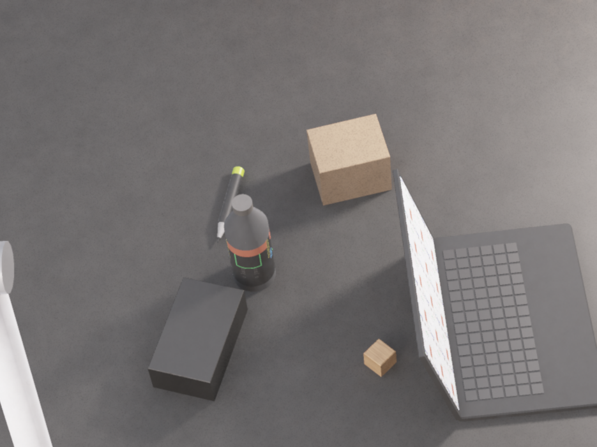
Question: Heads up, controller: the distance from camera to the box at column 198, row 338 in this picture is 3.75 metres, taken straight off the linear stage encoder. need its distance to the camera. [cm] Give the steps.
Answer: Depth ≈ 375.0 cm, as given
So the depth is 375.0 cm.
